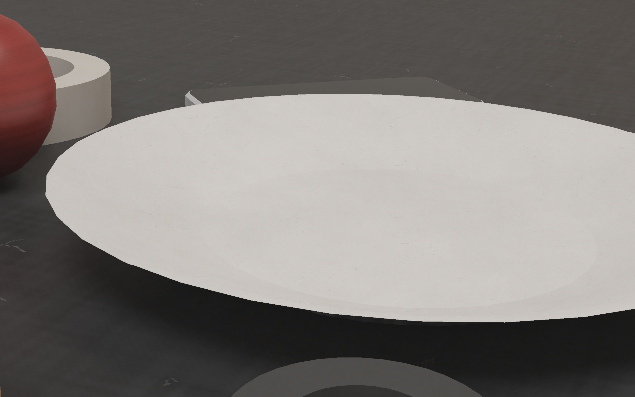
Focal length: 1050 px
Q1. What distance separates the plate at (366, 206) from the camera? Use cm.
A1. Approximately 38cm

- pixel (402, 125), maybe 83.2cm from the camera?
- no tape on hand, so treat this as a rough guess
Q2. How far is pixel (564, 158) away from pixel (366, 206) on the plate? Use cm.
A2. Approximately 8.9cm

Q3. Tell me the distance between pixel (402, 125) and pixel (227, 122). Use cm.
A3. Approximately 7.5cm

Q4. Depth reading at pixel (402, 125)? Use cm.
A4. Approximately 44.8cm

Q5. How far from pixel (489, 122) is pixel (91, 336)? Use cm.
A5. Approximately 22.1cm

